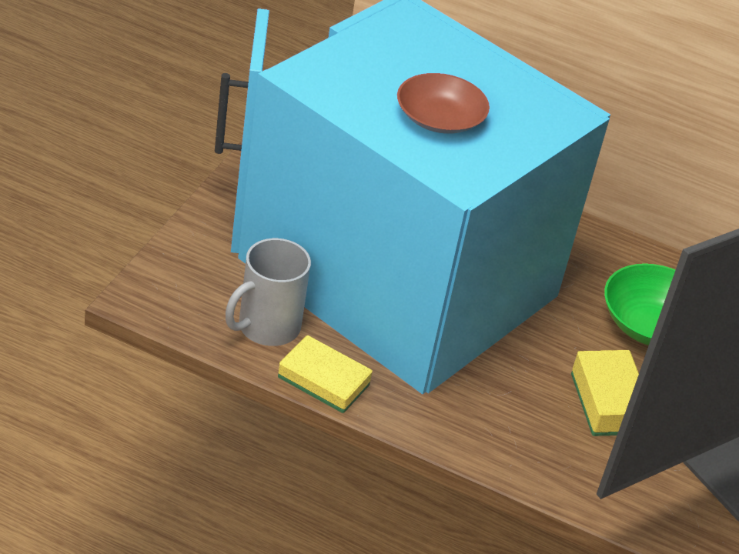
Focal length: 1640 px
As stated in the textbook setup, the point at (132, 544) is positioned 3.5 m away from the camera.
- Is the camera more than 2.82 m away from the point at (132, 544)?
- Yep
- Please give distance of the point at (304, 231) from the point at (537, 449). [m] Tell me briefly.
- Straight line: 0.53 m.
